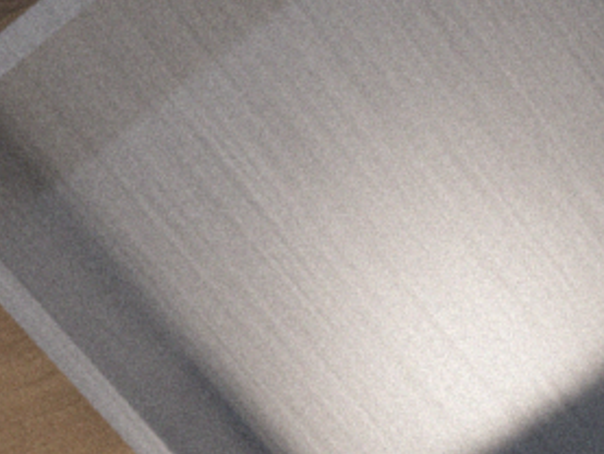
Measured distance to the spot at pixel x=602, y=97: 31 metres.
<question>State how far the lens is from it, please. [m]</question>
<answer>It looks closer to 0.339 metres, so I'd double-check that 31 metres.</answer>
